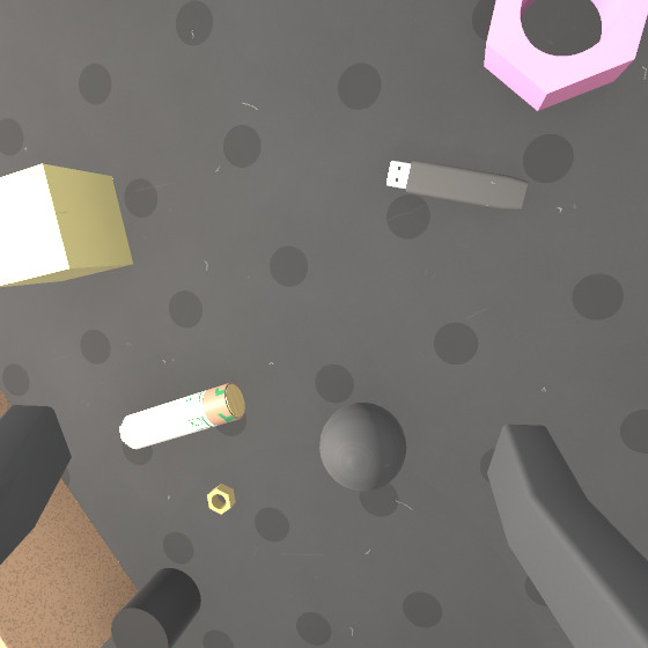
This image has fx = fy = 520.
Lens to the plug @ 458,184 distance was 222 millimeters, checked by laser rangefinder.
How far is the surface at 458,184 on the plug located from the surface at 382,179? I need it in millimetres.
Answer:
35 millimeters
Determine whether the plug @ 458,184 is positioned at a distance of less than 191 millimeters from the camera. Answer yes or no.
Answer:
no
